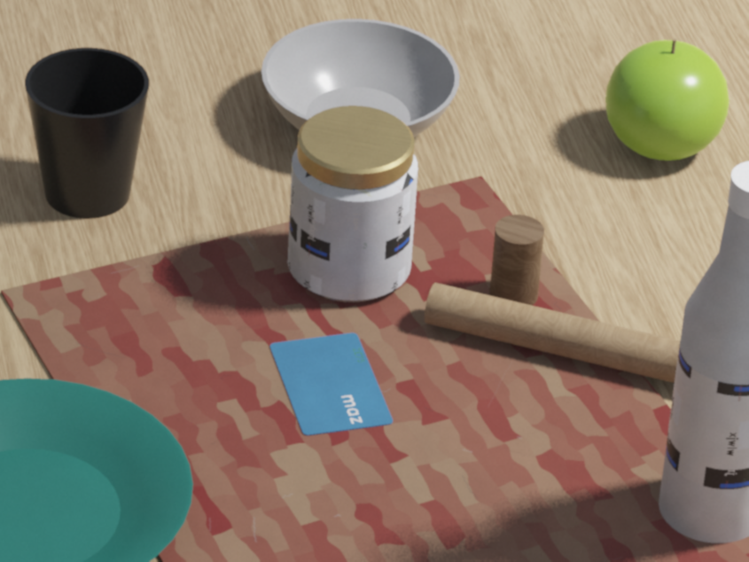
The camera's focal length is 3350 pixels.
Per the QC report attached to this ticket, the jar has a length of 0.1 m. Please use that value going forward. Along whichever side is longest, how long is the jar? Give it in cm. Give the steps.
True span = 10.0 cm (from the question)
Answer: 10.0 cm
